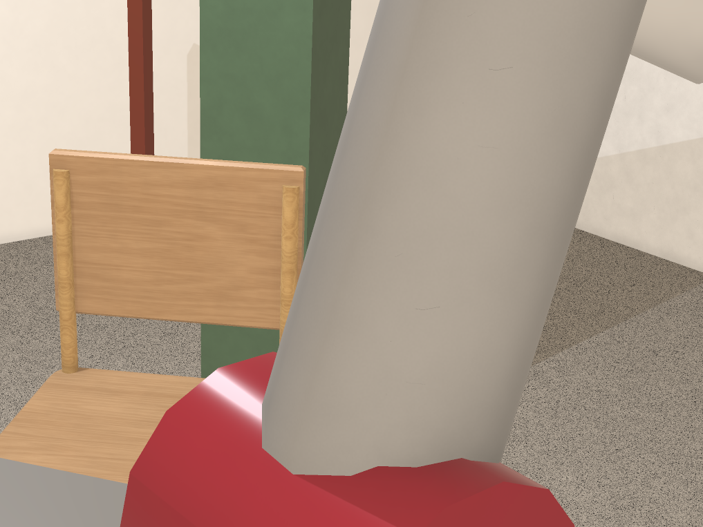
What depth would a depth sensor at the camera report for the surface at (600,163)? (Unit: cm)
433 centimeters
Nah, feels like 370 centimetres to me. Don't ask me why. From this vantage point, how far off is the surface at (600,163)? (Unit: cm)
433 centimeters
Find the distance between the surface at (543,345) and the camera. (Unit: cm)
341.1 centimeters
